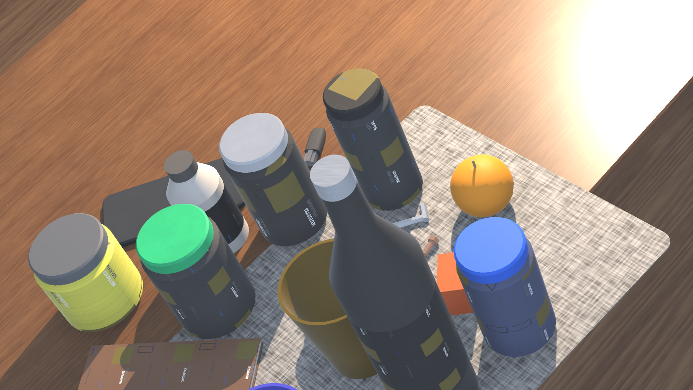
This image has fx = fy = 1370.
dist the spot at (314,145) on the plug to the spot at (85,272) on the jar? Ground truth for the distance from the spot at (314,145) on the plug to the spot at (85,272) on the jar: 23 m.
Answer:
That 23 m doesn't fit this picture. I'd estimate 0.276 m.
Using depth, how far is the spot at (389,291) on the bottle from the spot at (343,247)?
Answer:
Estimated: 0.049 m.
